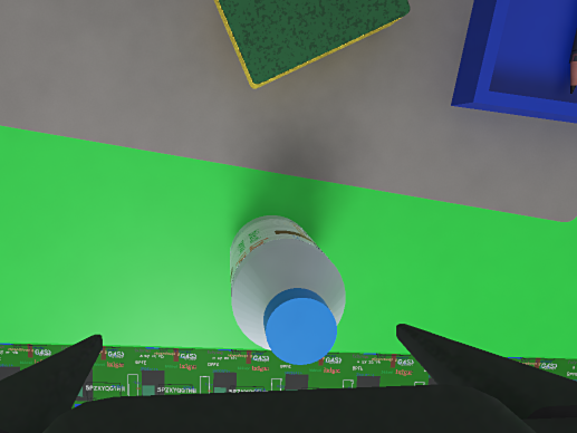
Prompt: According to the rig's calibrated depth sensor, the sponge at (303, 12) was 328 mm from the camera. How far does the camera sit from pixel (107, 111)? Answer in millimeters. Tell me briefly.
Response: Depth: 354 mm.

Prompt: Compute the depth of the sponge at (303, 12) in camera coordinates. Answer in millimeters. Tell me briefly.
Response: The depth is 328 mm.

